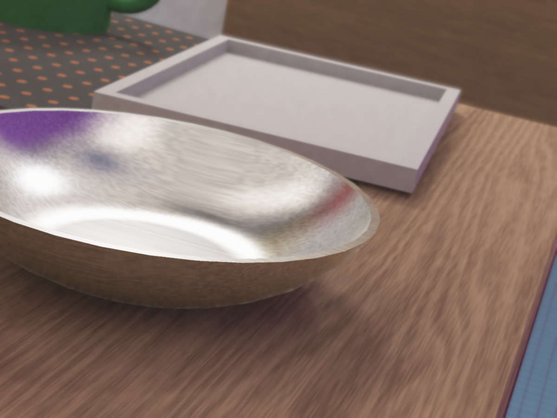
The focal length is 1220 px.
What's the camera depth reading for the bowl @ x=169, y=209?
approximately 46.1 cm
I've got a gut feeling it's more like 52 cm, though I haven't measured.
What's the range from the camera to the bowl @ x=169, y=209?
approximately 46.1 cm
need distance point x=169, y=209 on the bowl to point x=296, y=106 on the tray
approximately 22.2 cm
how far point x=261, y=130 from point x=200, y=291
approximately 22.4 cm
